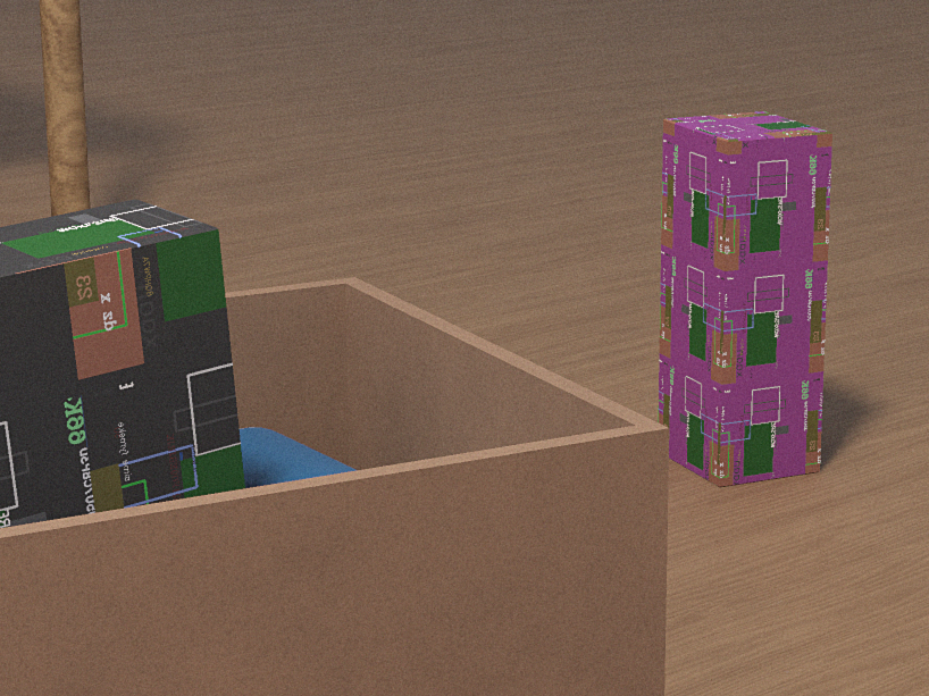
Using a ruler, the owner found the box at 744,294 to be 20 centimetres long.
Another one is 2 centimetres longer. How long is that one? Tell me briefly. It works out to 22 centimetres.
